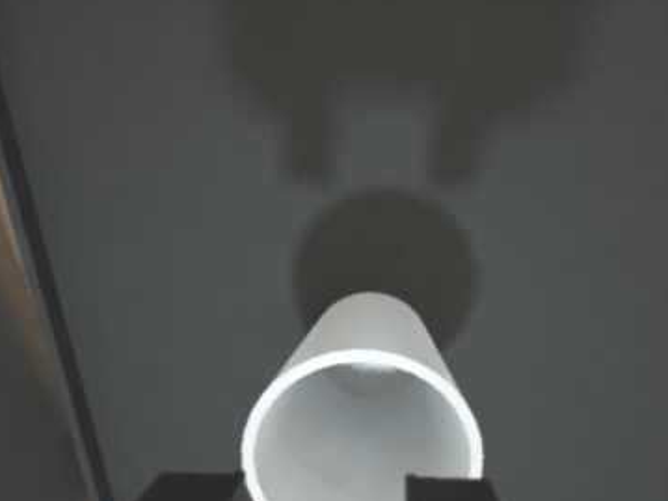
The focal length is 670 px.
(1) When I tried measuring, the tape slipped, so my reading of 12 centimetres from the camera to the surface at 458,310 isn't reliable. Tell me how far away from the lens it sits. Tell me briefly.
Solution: Somewhere near 25.6 centimetres.
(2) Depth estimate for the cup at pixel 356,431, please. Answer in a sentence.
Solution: It's roughly 24.2 centimetres from the lens.
